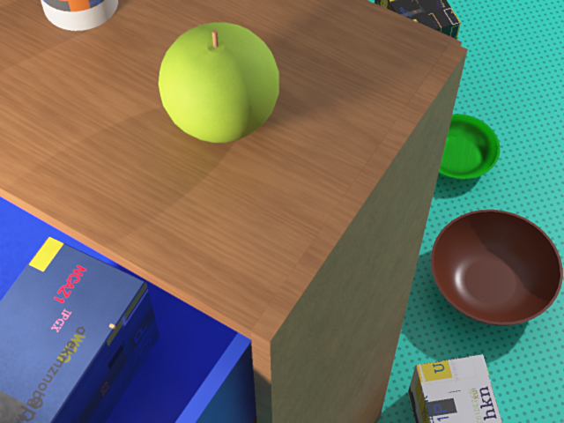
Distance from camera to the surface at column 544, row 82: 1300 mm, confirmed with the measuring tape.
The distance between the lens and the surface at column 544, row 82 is 1300 mm.
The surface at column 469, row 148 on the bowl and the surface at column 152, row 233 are 815 mm apart.
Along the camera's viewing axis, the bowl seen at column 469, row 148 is 1238 mm out.
